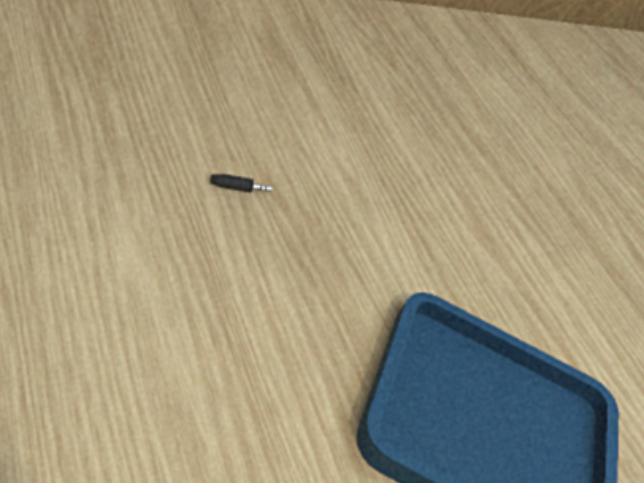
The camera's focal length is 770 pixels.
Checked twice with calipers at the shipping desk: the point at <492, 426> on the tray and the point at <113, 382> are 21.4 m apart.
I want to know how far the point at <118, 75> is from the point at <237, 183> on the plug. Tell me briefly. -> Close to 12.9 cm.
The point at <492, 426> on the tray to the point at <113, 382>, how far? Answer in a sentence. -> About 21.4 cm, going by the photo. Is 21.4 m a typo?
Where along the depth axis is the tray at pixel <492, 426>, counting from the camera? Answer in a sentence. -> The camera is 44.5 cm from the tray at pixel <492, 426>.
